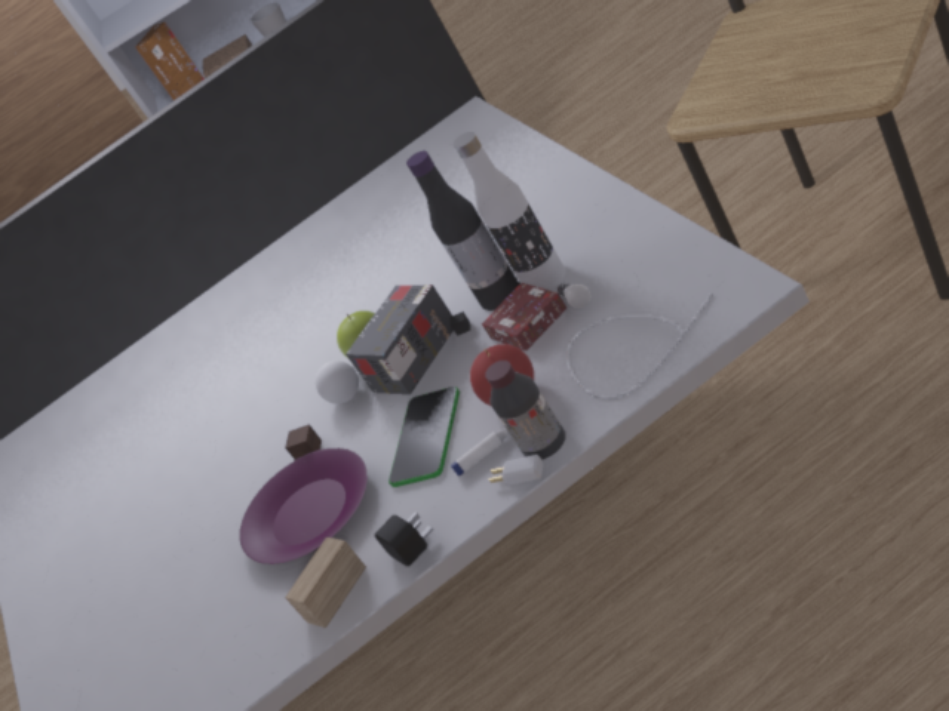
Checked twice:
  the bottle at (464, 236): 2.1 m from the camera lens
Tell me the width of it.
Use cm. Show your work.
Depth ~ 210.0 cm (as stated)
Opposite edges: (439, 241), (478, 216)
Apparent size = sqrt((478 - 439)**2 + (241 - 216)**2) = 46 px
Focal length ~ 1310 px
Physical size = depth * apparent size / focal length = 210.0 * 46 / 1310 = 7.4 cm
